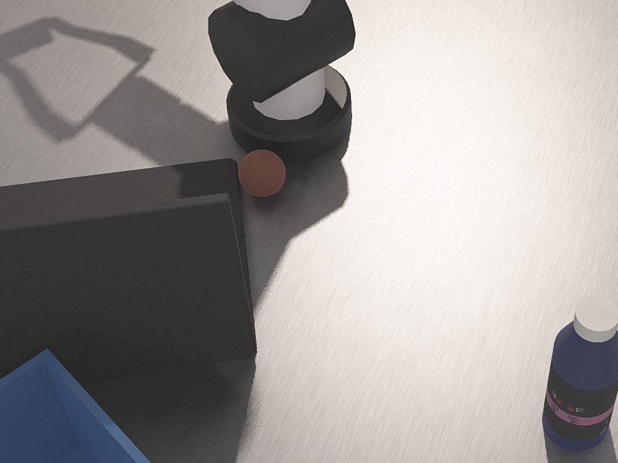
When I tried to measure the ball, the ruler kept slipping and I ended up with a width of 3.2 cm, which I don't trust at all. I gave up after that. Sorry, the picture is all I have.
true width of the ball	4.2 cm
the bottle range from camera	79.4 cm
